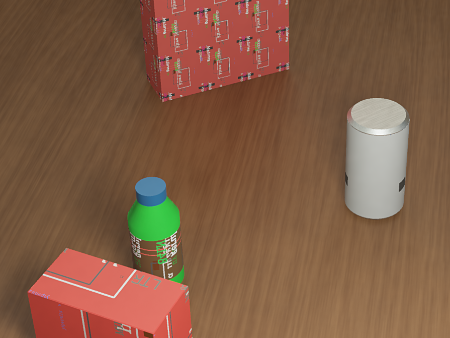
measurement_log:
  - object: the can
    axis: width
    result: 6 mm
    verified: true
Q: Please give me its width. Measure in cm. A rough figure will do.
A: It looks closer to 6 centimetres, so I'd double-check that 6 mm.
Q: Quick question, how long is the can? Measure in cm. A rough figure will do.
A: 13 centimetres
